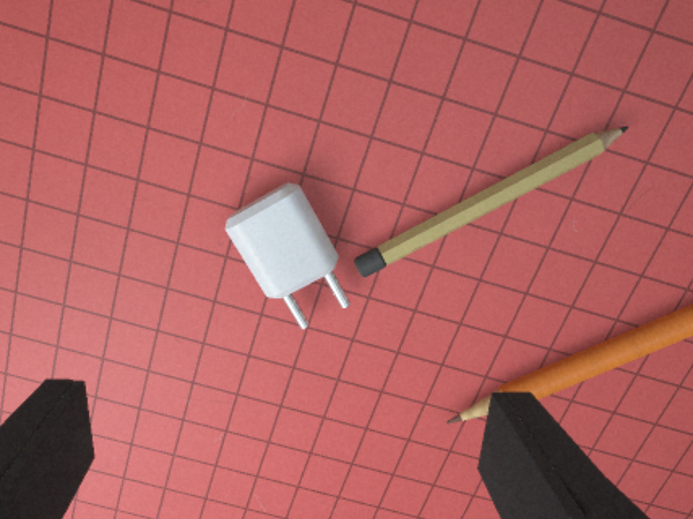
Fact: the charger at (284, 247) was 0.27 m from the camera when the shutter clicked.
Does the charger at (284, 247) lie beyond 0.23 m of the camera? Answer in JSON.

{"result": true}

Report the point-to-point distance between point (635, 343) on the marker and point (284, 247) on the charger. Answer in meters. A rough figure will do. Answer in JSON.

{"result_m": 0.2}

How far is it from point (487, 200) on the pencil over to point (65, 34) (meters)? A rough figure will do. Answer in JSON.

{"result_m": 0.22}

